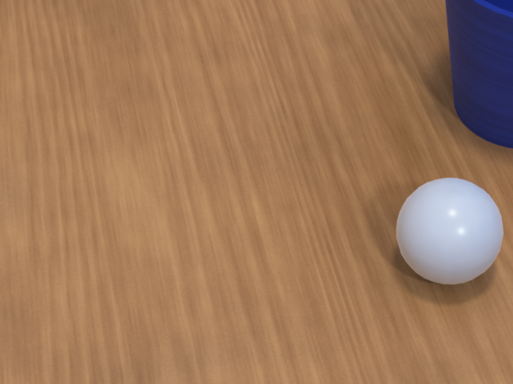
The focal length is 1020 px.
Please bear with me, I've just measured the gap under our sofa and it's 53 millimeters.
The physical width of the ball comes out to 39 millimeters.
